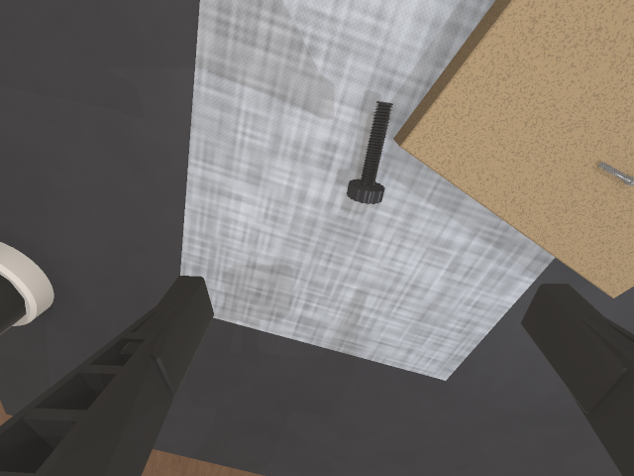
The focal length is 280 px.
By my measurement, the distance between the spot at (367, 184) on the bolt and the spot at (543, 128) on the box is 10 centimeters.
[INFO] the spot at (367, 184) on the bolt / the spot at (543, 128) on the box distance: 10 centimeters.
